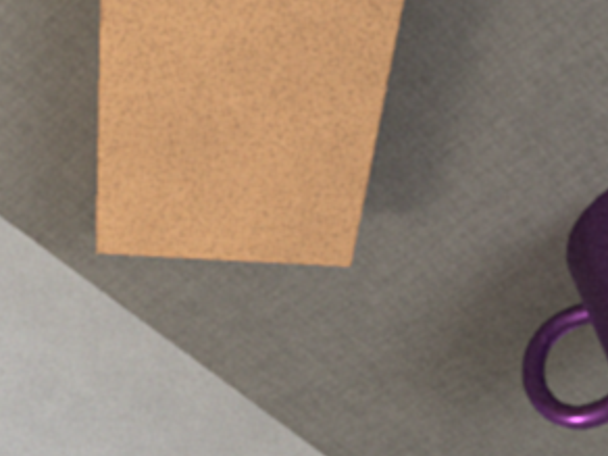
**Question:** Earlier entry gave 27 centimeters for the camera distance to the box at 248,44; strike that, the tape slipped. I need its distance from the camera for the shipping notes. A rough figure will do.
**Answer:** 37 centimeters

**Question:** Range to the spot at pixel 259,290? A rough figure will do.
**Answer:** 49 centimeters

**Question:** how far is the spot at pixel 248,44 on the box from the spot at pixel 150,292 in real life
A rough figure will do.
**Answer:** 16 centimeters

